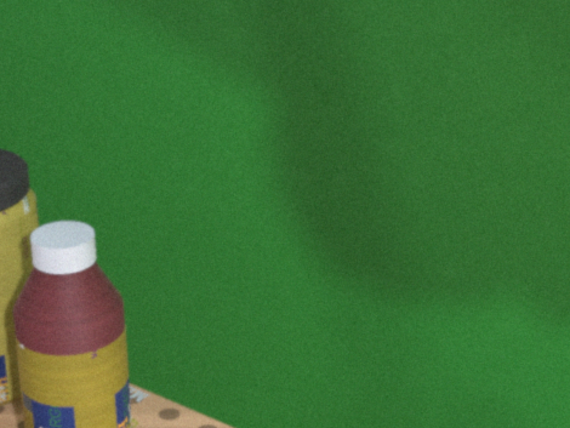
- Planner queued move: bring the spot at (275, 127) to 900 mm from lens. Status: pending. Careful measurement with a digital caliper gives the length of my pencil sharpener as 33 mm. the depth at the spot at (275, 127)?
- 893 mm
